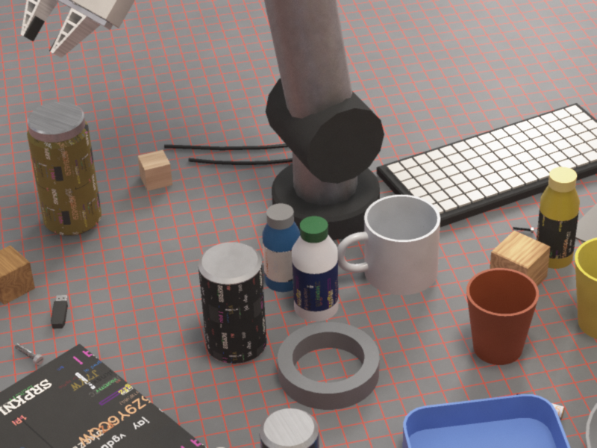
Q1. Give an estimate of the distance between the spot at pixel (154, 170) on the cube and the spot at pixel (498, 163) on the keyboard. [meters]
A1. 0.43

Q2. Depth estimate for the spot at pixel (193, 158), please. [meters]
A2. 1.77

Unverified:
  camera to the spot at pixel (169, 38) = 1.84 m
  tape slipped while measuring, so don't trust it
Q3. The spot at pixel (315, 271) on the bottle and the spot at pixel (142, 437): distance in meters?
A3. 0.26

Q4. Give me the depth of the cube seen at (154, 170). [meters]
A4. 1.71

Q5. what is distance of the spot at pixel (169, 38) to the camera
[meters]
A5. 2.01

